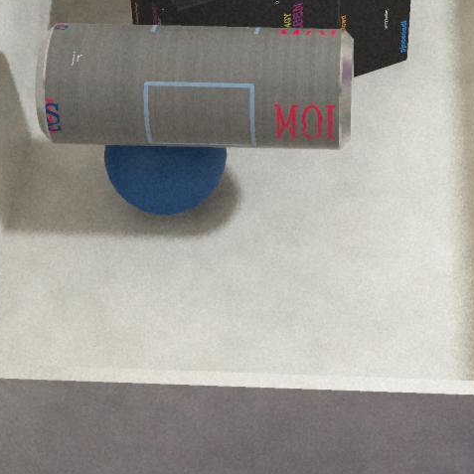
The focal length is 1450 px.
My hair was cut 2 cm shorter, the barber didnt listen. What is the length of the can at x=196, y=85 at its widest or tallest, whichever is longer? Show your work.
Distance from the camera ≈ 61.0 cm
Edges: (36, 82), (353, 89)
Size in pixels = sqrt((353 - 36)^2 + (89 - 82)^2) = 317 px
Real size = distance from the camera * size in pixels / focal length = 61.0 * 317 / 1450 = 13.3 cm
